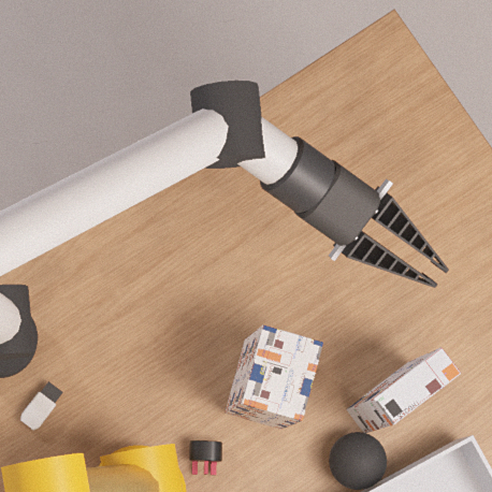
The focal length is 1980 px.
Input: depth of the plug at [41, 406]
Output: about 2.29 metres
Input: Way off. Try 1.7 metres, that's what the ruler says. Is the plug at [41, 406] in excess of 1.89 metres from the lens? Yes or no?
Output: no
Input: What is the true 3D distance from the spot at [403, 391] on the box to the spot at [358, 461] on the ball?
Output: about 0.1 metres
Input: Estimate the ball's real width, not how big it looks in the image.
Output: about 0.05 metres
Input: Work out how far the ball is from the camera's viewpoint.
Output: about 1.67 metres
